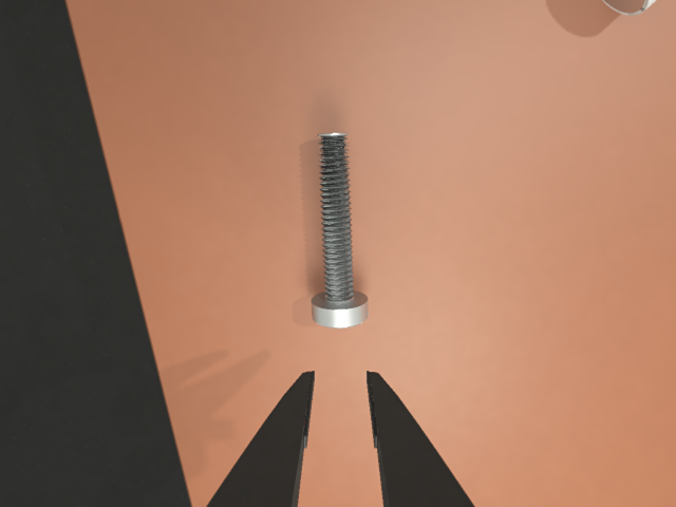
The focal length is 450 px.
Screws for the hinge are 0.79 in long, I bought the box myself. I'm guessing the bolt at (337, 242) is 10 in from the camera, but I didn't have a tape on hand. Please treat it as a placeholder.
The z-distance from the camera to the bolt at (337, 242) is 9 in.
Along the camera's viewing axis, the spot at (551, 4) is 8 in out.
